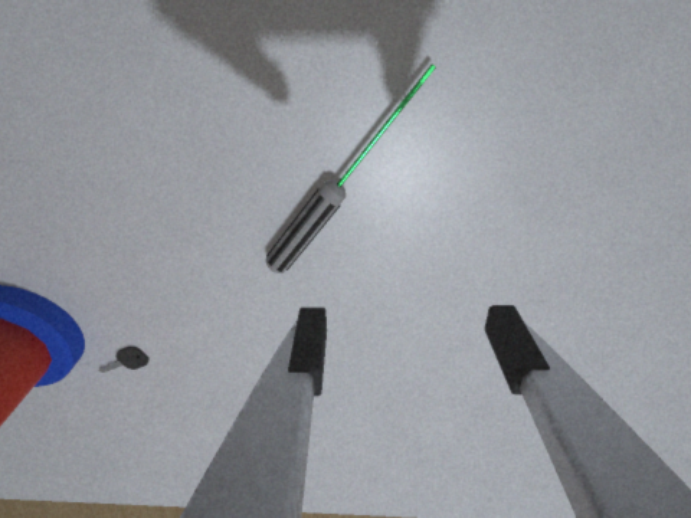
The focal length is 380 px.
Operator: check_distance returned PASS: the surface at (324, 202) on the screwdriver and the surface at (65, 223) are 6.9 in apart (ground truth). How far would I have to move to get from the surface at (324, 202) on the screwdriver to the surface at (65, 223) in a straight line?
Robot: 6.9 in
